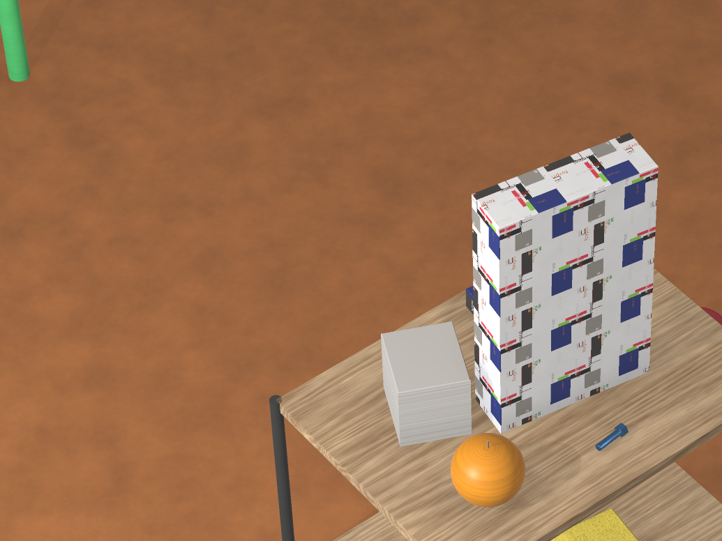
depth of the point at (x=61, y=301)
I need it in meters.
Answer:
About 3.65m
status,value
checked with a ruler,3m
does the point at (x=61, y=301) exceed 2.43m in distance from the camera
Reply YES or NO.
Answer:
YES
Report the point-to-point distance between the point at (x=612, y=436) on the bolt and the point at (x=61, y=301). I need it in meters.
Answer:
About 0.71m
